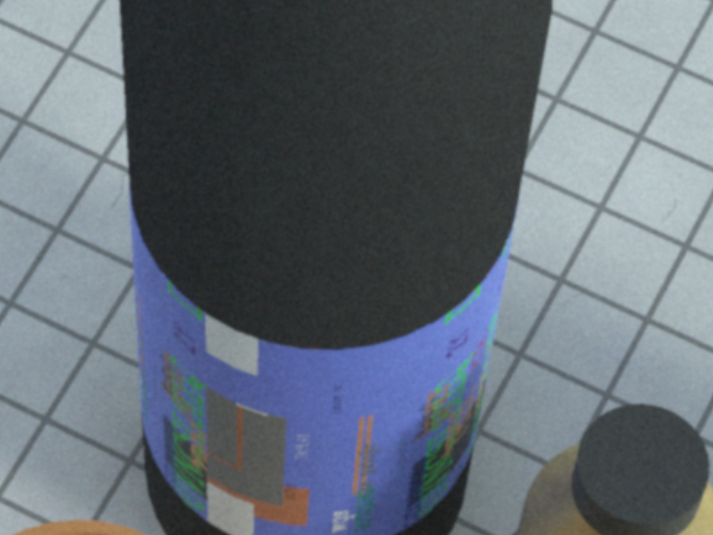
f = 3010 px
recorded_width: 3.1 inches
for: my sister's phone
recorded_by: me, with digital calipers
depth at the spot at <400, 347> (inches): 26.2
